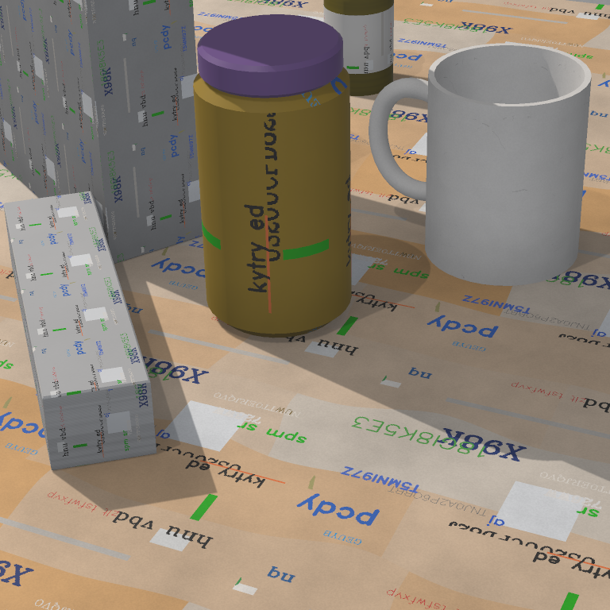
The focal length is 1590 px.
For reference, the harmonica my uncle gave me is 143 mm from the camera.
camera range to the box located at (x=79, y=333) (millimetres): 702
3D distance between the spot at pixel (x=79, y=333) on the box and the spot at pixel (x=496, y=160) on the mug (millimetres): 218
